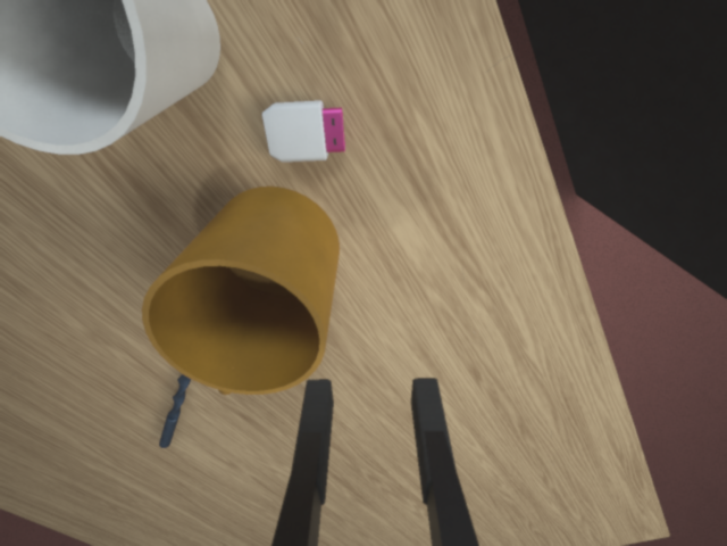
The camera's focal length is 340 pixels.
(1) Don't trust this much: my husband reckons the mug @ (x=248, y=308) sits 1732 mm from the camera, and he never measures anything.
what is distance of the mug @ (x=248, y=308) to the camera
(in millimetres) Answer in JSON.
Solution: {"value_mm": 232}
